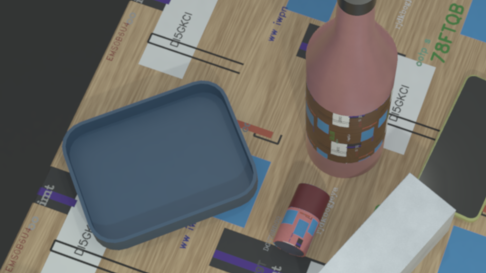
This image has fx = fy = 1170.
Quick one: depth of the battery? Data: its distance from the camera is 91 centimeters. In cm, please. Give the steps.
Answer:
Depth = 91.0 cm, as given
No estimate is needed, so the answer is 91.0 cm.
